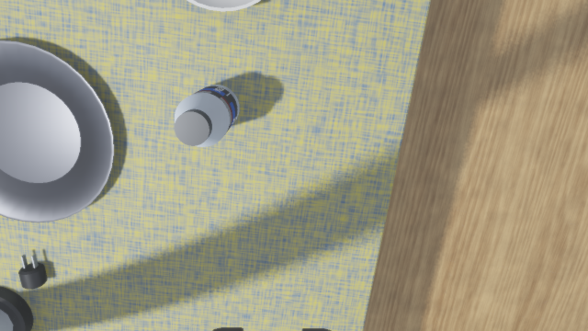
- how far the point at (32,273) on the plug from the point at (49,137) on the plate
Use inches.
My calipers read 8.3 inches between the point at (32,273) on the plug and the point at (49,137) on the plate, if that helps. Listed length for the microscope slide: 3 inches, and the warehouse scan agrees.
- 8.3 inches.
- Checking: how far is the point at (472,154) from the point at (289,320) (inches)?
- 39.1 inches.
